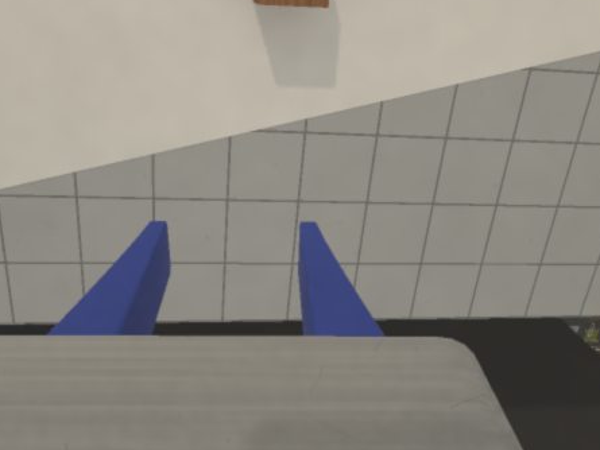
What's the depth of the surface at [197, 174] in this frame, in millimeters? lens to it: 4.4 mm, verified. That 4.4 mm doesn't fit this picture. I'd estimate 295 mm.
